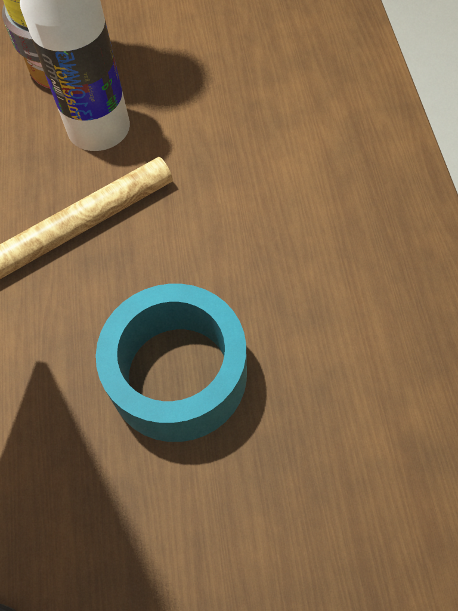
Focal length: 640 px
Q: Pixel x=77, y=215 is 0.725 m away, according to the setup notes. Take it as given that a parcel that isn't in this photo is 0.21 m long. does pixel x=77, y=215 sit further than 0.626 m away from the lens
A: Yes.
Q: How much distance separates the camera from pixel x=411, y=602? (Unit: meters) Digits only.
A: 0.563
